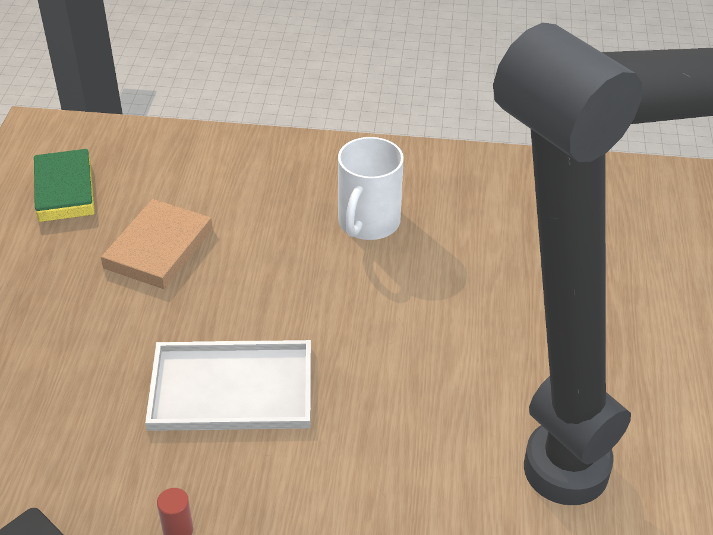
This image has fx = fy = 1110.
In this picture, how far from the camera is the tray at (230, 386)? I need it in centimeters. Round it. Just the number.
119
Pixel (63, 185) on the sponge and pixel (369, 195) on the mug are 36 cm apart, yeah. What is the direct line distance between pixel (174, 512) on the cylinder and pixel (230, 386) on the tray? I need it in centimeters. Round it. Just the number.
18
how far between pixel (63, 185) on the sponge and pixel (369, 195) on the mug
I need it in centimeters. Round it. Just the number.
36
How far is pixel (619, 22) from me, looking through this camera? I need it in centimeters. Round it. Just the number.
319
